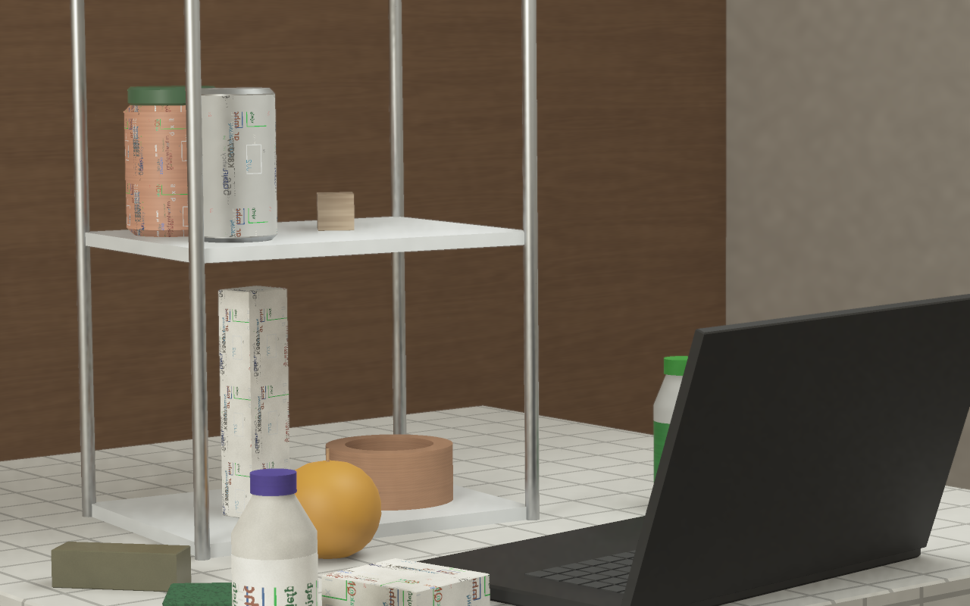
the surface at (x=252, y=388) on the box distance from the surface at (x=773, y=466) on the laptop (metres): 0.5
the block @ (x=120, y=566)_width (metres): 0.03
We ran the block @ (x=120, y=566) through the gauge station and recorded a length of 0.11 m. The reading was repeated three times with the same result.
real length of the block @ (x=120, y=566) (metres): 0.11
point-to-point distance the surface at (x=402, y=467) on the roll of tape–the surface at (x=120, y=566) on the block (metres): 0.35
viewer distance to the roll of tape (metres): 2.37
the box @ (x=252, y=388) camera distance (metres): 2.32
